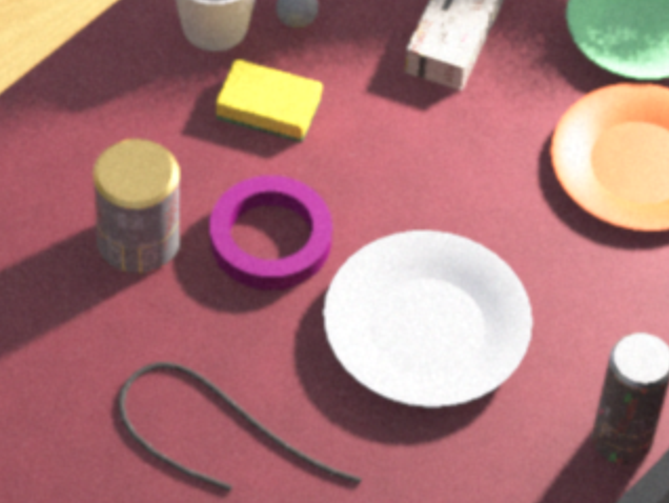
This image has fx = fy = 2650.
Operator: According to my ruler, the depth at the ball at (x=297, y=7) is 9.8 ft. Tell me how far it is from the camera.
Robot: 9.8 ft
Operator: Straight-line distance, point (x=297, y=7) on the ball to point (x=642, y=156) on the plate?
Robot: about 1.4 ft
